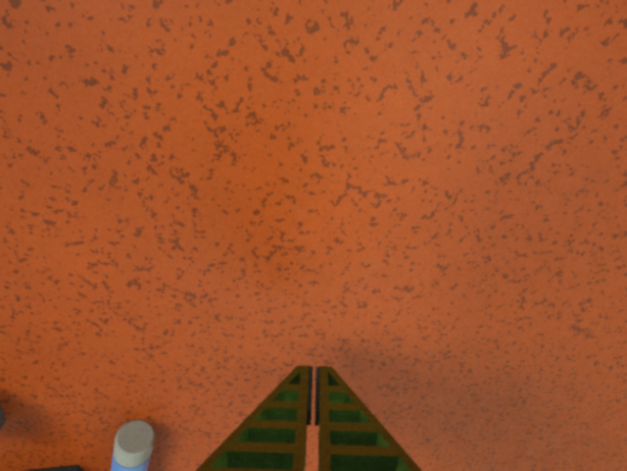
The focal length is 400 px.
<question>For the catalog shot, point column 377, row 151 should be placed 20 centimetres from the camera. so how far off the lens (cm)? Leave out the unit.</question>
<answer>10.9</answer>
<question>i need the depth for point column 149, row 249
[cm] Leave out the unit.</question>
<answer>12.5</answer>
